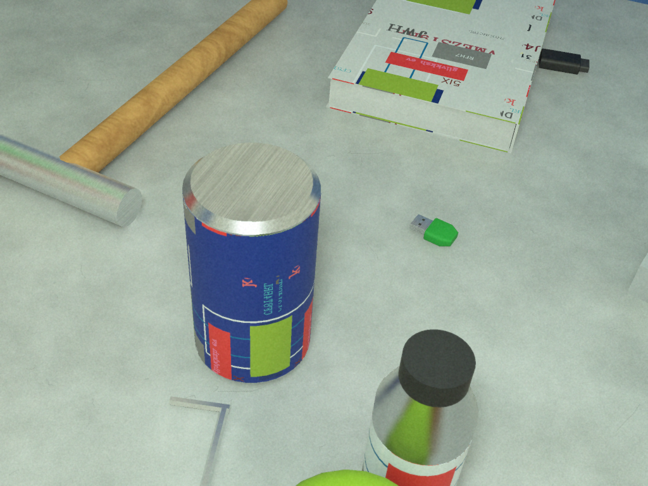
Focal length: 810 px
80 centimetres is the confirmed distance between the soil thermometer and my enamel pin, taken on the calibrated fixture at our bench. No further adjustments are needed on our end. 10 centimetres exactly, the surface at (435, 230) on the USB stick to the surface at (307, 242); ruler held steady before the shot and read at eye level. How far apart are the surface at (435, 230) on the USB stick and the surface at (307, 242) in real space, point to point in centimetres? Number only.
10
